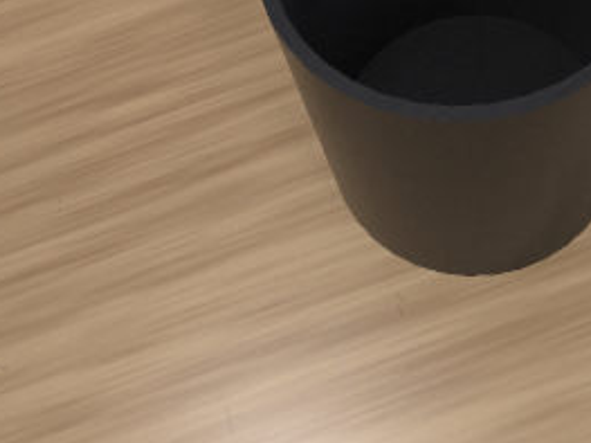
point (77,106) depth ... 11 inches
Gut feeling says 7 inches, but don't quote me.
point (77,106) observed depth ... 11 inches
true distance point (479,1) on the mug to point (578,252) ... 3 inches
